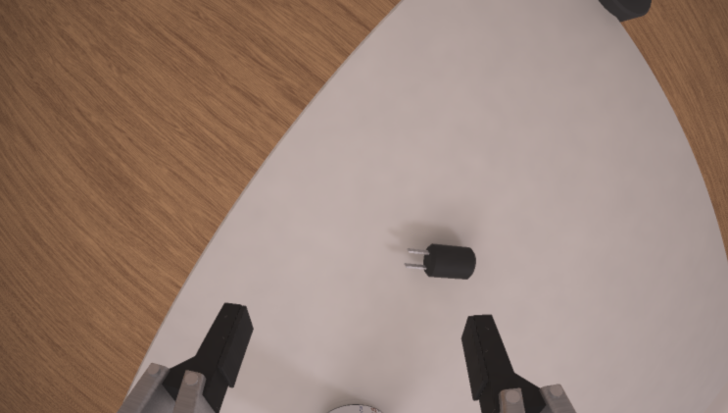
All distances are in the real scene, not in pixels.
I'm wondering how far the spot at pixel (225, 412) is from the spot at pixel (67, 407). Close to 244.2 centimetres.
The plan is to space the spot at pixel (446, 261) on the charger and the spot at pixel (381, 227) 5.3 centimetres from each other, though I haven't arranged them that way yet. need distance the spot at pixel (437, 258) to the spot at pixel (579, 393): That's roughly 33.2 centimetres.
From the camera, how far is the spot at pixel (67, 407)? 138.2 centimetres.
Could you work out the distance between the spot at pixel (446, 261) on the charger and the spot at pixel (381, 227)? roughly 5.8 centimetres
